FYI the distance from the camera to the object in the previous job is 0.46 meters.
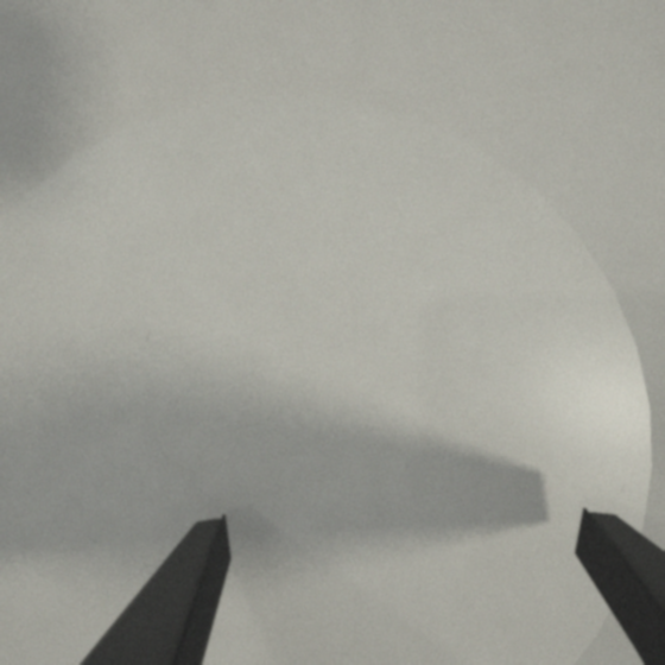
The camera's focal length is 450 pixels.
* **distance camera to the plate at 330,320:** 0.08 meters
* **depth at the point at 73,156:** 0.08 meters
